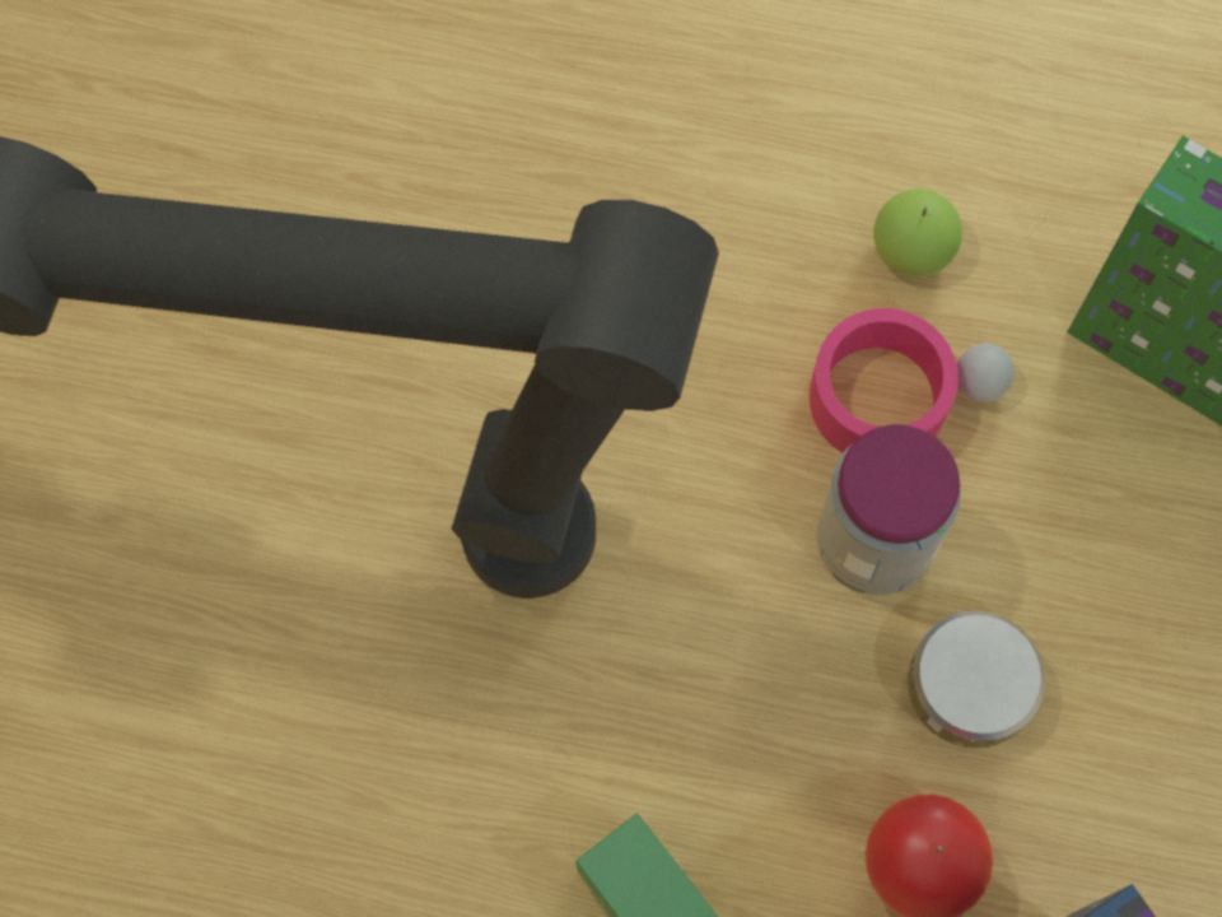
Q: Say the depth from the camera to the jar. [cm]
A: 118.4 centimetres
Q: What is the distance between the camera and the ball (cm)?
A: 130.8 centimetres
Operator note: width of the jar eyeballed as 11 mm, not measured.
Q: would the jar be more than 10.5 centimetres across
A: nope
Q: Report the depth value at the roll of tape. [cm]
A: 133.5 centimetres
